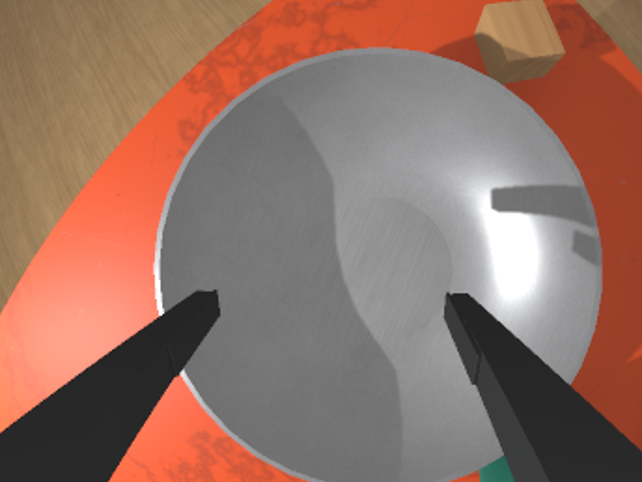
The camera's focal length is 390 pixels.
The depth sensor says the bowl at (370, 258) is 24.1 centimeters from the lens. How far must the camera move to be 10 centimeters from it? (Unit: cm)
That comes to 14.1 centimeters.

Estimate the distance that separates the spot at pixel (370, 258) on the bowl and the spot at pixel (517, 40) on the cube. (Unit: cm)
From the spot at pixel (370, 258) on the bowl to the spot at pixel (517, 40) on the cube it is 16.4 centimeters.

